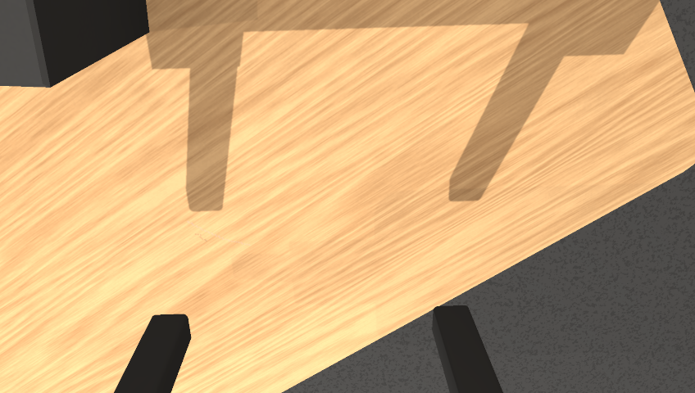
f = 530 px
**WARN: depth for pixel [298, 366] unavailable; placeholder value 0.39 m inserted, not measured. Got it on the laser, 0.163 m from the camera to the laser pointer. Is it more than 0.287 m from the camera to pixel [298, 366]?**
No

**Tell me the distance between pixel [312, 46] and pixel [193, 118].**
0.041 m

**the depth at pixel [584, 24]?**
0.15 m

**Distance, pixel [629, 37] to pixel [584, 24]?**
0.014 m

